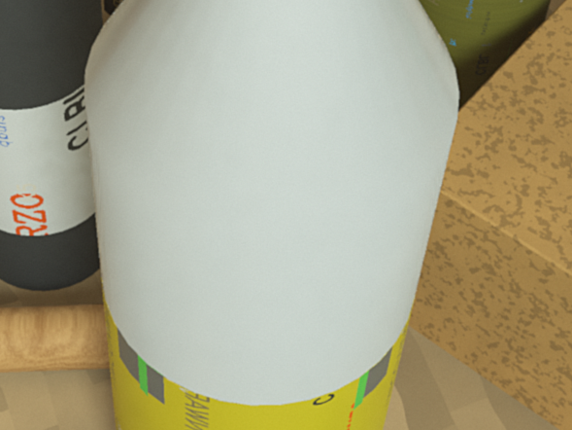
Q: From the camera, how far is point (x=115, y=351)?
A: The camera is separated from point (x=115, y=351) by 38.9 centimeters.
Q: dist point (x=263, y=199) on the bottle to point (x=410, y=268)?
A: Taking depth into account, point (x=263, y=199) on the bottle and point (x=410, y=268) are 6.3 centimeters apart.
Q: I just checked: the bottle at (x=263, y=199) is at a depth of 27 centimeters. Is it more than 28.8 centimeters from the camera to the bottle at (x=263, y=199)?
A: no
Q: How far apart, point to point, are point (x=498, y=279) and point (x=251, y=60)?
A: Going straight from point (x=498, y=279) to point (x=251, y=60) covers 21.8 centimeters.
